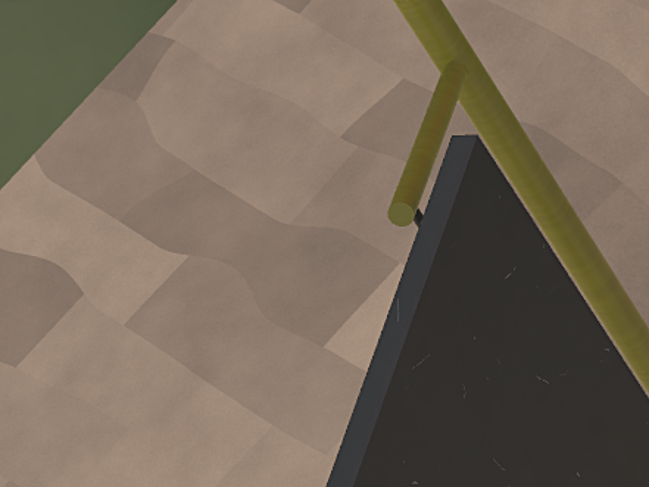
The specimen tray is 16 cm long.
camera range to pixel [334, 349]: 149 cm
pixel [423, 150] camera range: 98 cm
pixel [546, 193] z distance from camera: 108 cm
